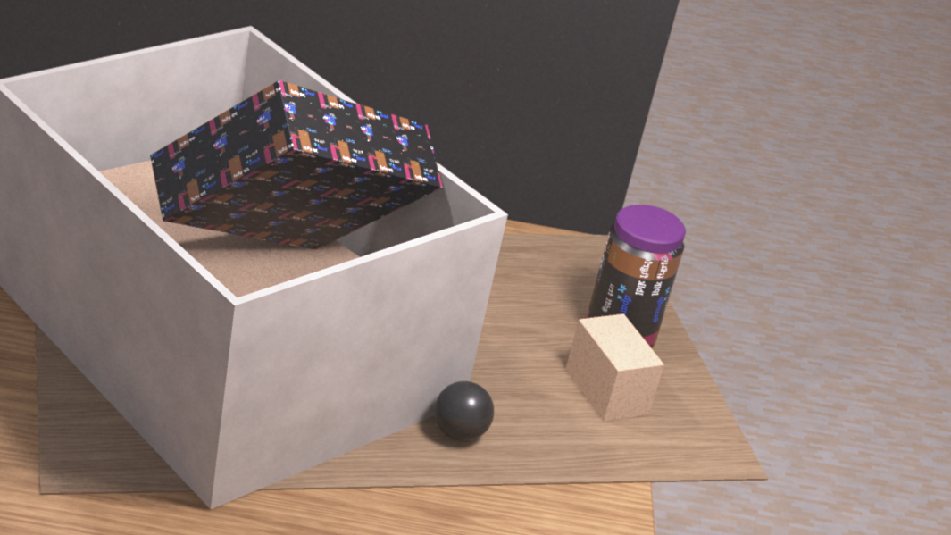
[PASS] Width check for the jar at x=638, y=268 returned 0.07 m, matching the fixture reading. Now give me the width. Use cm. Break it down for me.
Physical size = 7.0 cm, as given
So the width is 7.0 cm.
